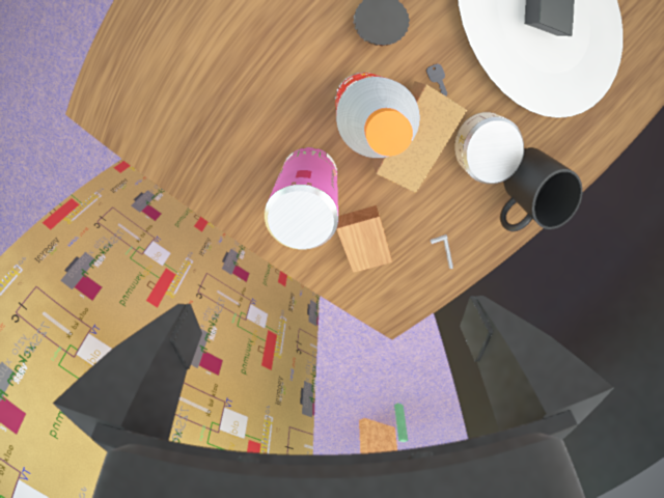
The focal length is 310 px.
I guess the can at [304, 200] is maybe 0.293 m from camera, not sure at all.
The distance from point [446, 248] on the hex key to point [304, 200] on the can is 0.257 m.
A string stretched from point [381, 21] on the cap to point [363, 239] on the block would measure 0.258 m.
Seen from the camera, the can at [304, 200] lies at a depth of 0.257 m.
